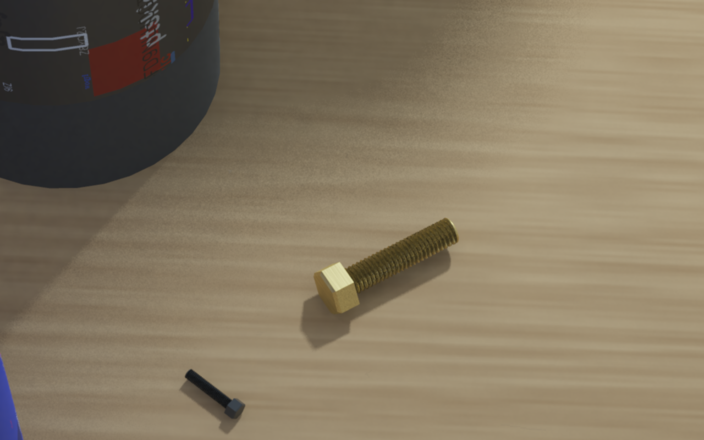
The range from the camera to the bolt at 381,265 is 0.48 metres.
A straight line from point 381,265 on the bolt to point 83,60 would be 0.1 metres long.
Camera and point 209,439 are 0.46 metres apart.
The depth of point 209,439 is 0.46 metres.
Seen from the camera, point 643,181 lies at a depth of 0.51 metres.
